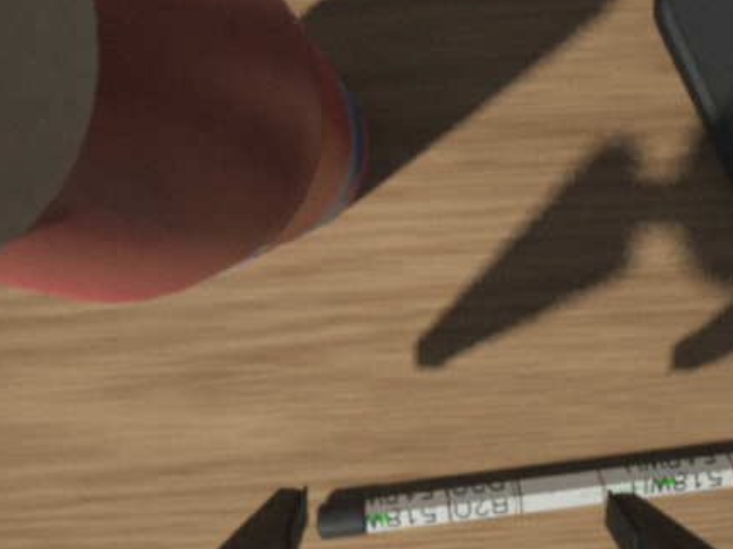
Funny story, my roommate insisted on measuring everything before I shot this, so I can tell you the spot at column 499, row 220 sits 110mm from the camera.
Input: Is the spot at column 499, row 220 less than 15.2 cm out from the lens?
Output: Yes.
